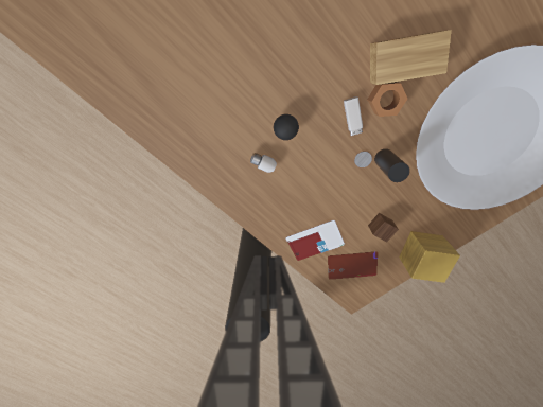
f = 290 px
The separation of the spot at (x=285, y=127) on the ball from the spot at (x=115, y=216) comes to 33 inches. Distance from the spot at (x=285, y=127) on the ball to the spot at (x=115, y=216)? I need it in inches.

33 inches

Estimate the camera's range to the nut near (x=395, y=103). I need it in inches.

~11.4 inches

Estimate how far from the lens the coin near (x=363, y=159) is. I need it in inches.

~12.8 inches

